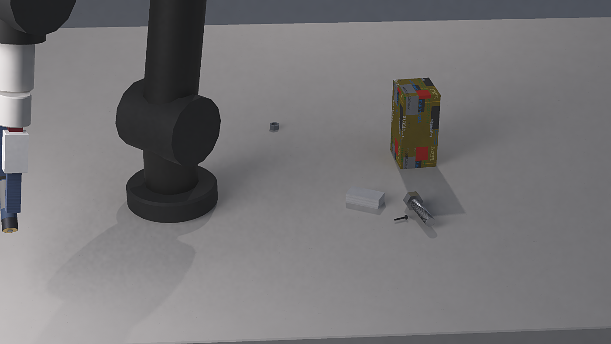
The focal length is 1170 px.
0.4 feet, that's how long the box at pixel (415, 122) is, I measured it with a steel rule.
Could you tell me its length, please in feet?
0.4 feet
